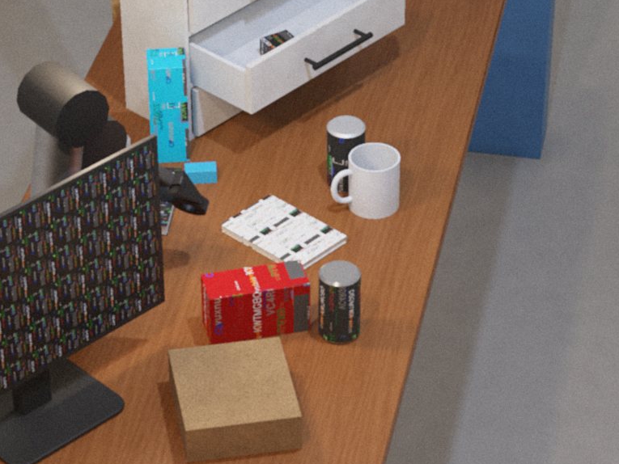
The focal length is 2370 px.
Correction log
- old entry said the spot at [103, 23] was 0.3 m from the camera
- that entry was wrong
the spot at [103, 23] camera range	6.3 m
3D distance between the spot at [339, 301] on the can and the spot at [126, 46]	0.8 m
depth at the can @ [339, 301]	3.7 m
